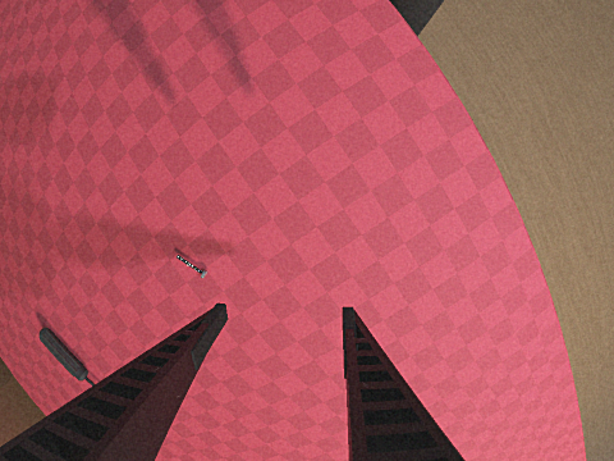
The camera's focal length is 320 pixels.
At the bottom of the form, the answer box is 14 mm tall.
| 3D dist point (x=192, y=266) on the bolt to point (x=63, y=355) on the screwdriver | 216 mm |
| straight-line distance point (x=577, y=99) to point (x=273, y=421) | 1485 mm |
